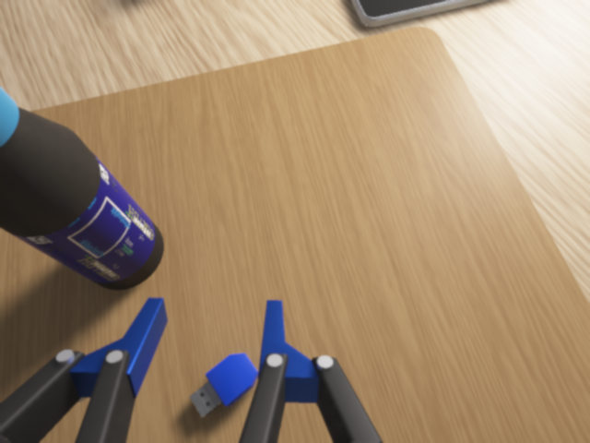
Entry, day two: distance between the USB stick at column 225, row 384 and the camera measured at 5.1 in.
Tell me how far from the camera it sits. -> 5.1 in
